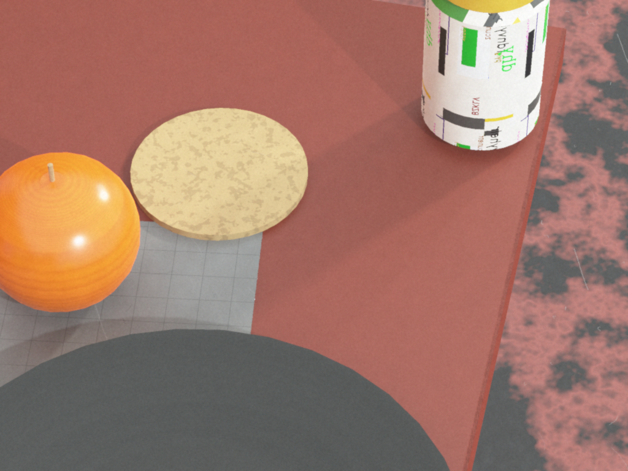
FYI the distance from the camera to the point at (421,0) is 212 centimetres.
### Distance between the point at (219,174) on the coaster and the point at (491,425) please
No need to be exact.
Approximately 76 centimetres.

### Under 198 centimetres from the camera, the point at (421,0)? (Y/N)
N.

